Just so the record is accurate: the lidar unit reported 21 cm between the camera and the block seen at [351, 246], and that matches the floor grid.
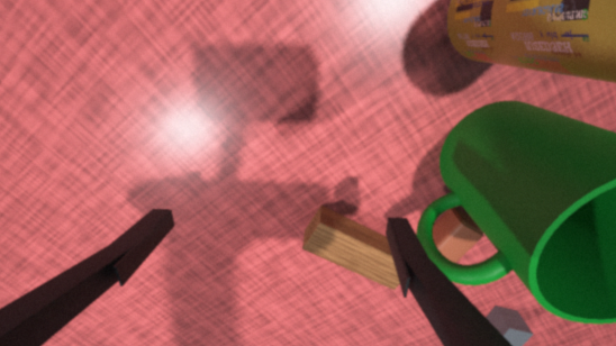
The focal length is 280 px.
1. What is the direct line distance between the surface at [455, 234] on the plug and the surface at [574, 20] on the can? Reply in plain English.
15.5 cm
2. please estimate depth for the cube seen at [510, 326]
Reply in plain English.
Depth: 24 cm.
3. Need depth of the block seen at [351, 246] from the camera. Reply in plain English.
It's 21 cm away.
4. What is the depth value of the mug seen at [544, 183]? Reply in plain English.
It's 11 cm away.
